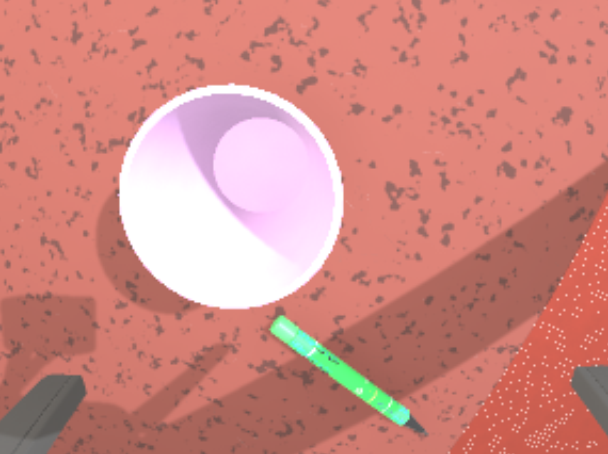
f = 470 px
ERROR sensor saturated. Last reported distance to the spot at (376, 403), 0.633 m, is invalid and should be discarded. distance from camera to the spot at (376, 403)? Close to 0.289 m.
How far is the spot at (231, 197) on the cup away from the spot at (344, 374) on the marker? Close to 0.13 m.
